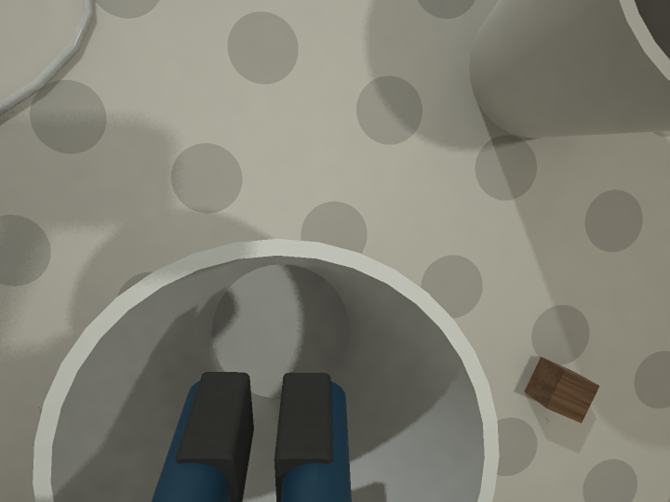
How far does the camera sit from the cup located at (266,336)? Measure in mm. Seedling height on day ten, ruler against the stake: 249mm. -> Approximately 181mm.
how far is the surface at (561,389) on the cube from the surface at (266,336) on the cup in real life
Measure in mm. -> Approximately 120mm.
